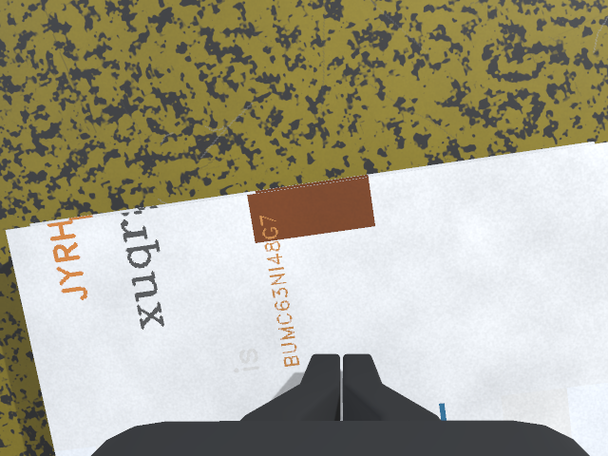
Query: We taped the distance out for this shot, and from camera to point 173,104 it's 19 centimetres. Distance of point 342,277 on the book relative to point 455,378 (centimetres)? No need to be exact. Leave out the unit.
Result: 4
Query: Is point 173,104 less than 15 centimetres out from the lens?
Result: no
